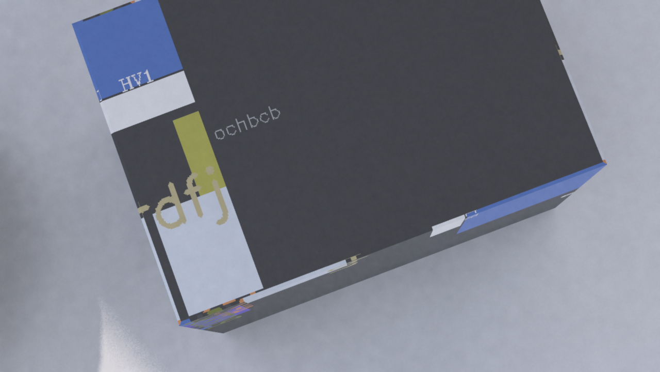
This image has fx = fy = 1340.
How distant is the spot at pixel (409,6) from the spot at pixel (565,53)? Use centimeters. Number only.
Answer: 10.6
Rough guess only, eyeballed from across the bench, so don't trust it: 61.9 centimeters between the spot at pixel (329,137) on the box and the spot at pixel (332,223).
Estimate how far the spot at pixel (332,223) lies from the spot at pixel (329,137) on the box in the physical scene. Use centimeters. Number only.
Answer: 2
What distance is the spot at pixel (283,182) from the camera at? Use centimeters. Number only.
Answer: 31.7
